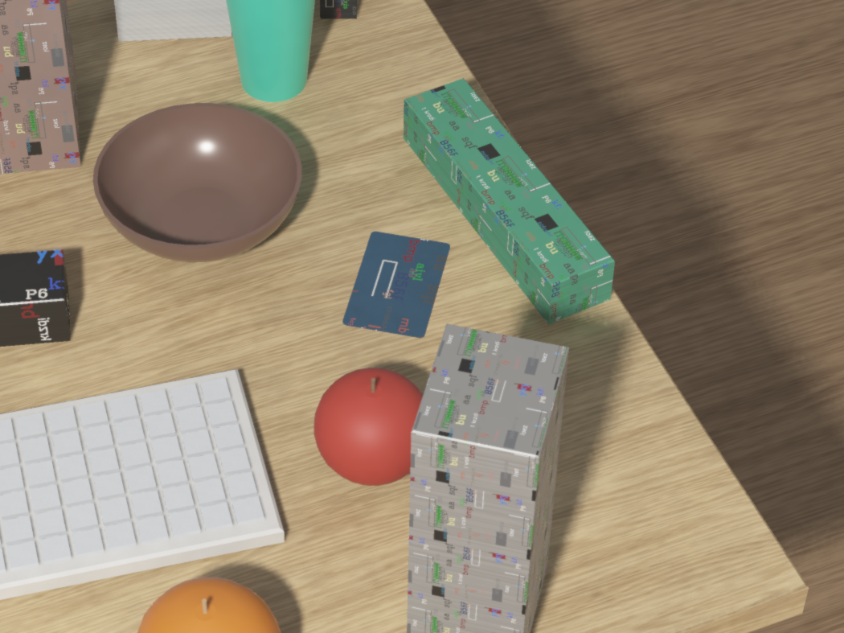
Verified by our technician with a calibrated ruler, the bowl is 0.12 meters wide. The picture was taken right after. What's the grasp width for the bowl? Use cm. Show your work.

Real size = 12.0 cm (given)
Answer: 12.0 cm
